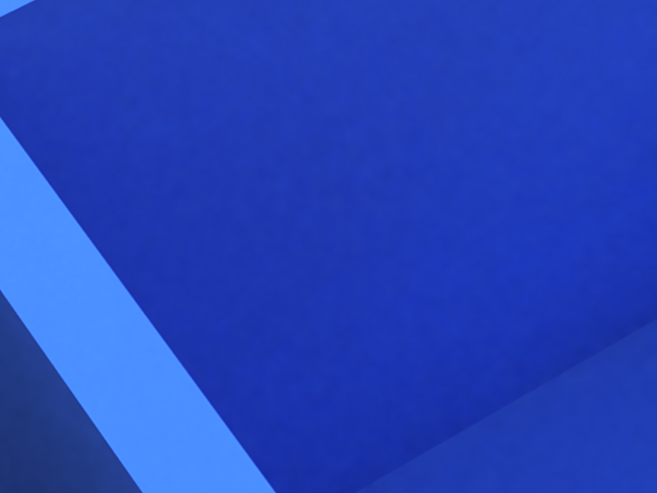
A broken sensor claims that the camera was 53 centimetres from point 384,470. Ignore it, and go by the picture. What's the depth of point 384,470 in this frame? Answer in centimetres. 47 centimetres
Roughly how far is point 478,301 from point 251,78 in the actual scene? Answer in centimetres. 9.9 centimetres
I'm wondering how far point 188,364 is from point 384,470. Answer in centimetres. 7.8 centimetres
